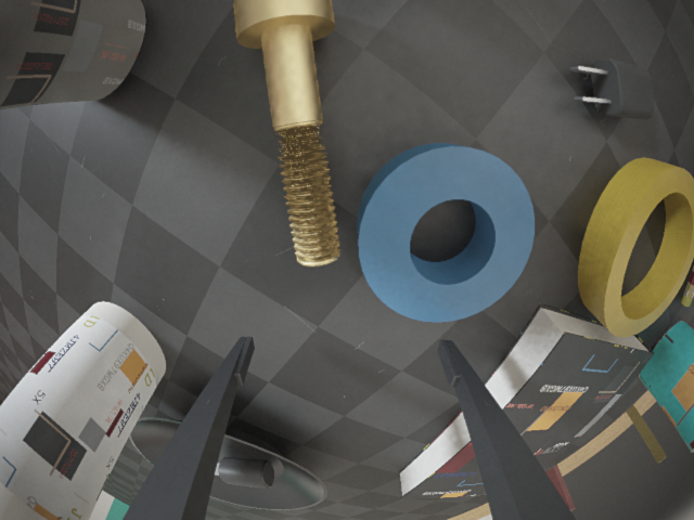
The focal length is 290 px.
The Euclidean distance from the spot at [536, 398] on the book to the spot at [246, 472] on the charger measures 8.2 inches.
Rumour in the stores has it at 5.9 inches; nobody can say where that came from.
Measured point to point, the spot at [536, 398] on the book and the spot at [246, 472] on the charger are 8.2 inches apart.
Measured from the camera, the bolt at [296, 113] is 3 inches away.
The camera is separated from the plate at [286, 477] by 8 inches.
